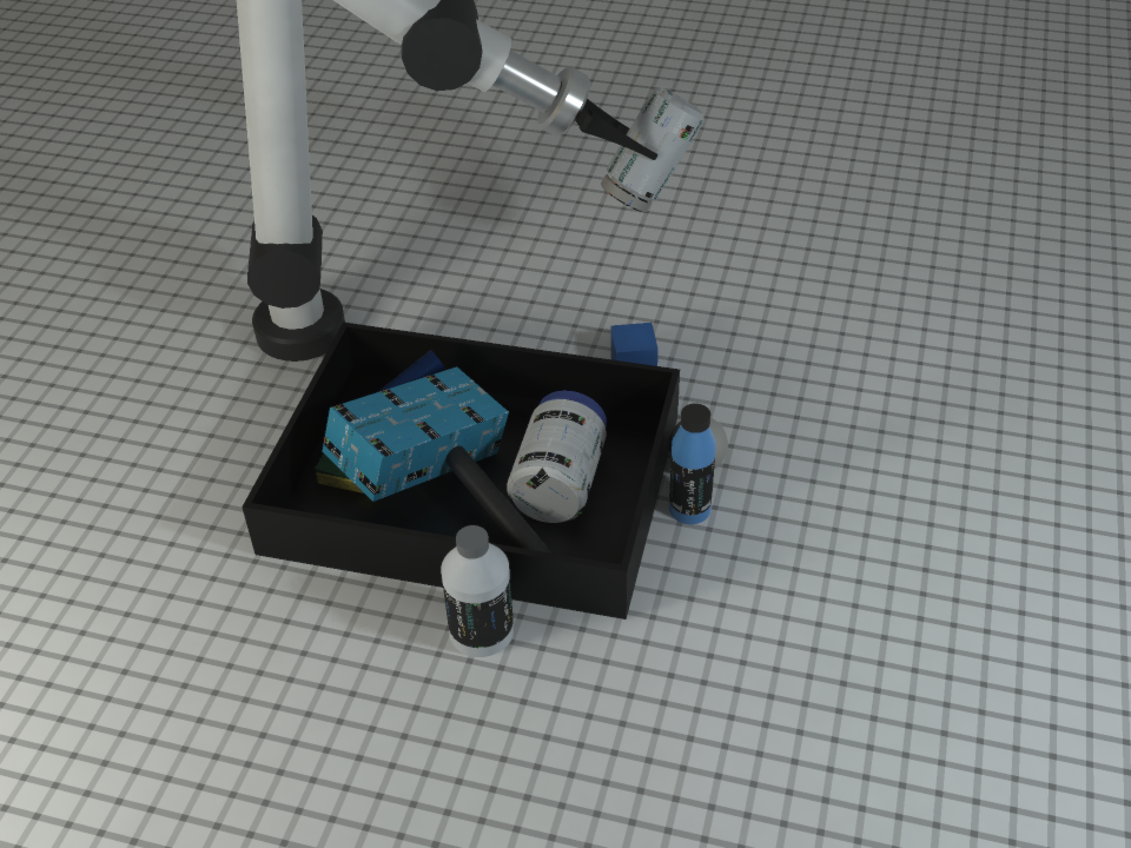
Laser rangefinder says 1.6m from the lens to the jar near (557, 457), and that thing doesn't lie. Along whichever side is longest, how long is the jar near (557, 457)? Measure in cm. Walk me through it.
Distance = 160.0 cm (from the question)
Opposite edges: (537, 519), (579, 393)
Size in the image = √((579 − 537)² + (519 − 393)²) = 133 px
Focal length ≈ 1360 px
Physical size = distance × size in the image ÷ focal length = 160.0 × 133 ÷ 1360 = 15.6 cm
